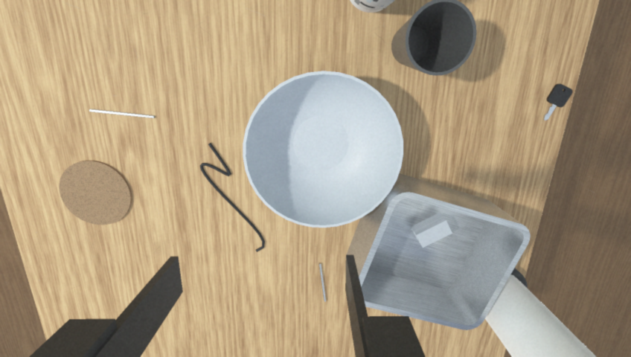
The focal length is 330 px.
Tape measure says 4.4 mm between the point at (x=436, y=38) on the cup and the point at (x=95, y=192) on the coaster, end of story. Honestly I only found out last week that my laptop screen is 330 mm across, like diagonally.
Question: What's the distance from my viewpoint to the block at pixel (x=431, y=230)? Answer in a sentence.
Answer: Its depth is about 438 mm.

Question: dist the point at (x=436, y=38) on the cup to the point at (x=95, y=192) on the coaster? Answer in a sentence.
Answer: 4.4 mm can't be right. It looks like about 466 mm.

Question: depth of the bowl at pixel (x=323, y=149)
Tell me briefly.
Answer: 422 mm from the camera.

